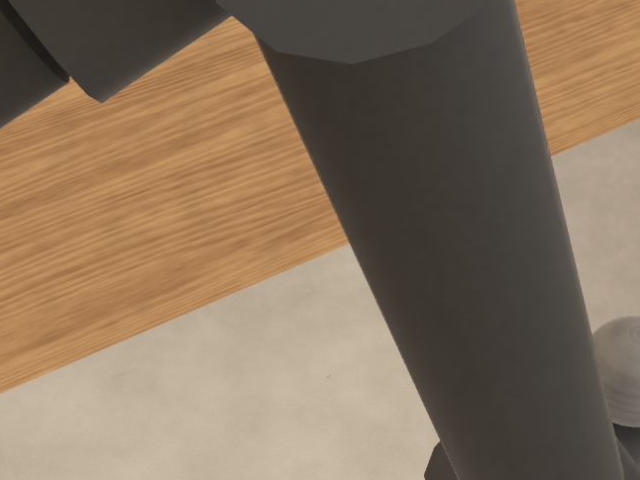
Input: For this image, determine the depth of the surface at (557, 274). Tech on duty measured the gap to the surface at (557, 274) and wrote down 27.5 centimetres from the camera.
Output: 27.5 centimetres
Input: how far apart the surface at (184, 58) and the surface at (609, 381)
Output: 148.7 centimetres
